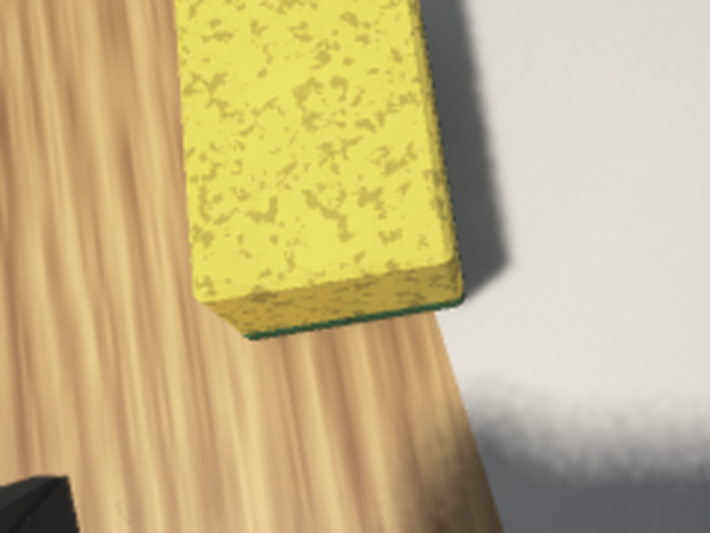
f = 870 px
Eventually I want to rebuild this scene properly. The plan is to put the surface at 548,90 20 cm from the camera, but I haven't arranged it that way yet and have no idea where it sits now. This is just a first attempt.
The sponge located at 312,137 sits 22 cm from the camera.
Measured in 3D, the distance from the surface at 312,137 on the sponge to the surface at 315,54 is 2.3 cm.
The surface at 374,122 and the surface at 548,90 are 6.6 cm apart.
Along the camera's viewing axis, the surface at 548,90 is 25.6 cm out.
